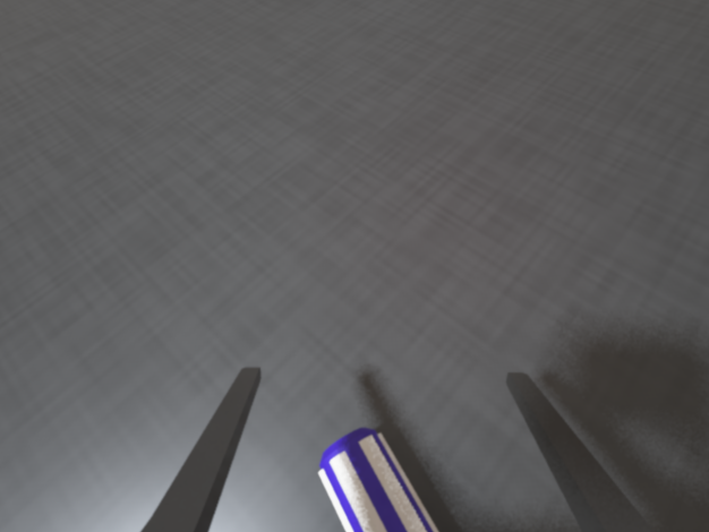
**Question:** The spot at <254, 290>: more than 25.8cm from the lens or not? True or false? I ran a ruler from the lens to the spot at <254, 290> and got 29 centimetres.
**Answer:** True.

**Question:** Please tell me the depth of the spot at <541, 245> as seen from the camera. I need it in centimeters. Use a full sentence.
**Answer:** The camera sees the spot at <541, 245> at a depth of 29.3cm.

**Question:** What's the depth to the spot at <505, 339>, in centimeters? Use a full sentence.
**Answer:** Relative to the camera, the spot at <505, 339> sits at a depth of 25.7cm.

